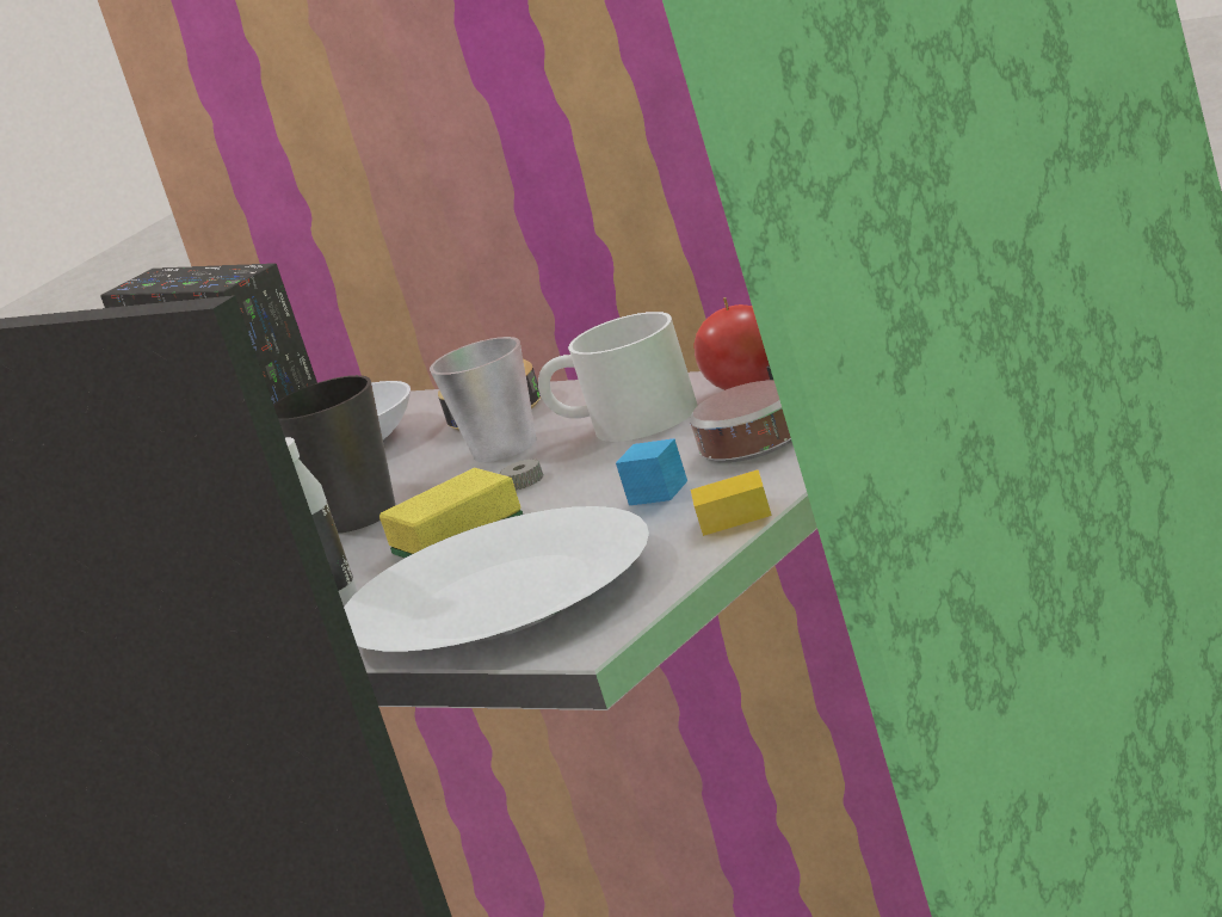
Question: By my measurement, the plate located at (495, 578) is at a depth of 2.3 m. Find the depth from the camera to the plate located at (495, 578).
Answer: The stated value is 2.3 m.

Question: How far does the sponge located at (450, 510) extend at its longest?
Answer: 0.11 m end to end.

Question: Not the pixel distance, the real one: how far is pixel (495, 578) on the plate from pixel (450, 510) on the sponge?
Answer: It comes to 0.11 m.

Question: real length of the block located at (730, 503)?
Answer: It's 0.05 m long.

